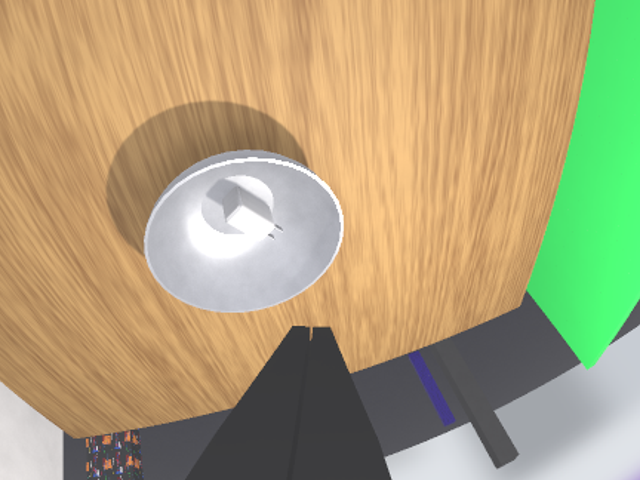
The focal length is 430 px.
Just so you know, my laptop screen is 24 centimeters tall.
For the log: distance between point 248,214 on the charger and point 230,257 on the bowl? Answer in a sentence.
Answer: That's roughly 8.8 centimeters.
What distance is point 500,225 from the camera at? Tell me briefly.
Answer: Close to 60.1 centimeters.
